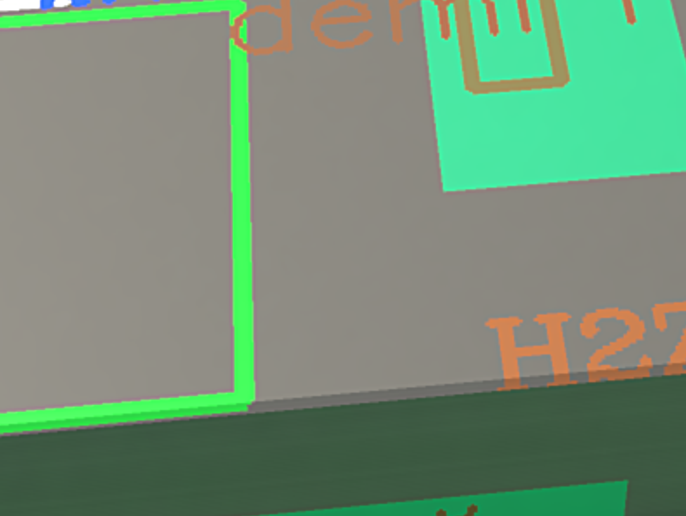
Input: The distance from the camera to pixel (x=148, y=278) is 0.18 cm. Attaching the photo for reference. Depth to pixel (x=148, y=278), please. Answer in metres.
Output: About 0.181 m, going by the photo. Is 0.18 cm a typo?
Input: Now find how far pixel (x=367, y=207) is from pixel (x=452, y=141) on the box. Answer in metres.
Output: 0.013 m.
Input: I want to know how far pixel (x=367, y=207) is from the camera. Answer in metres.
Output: 0.185 m.
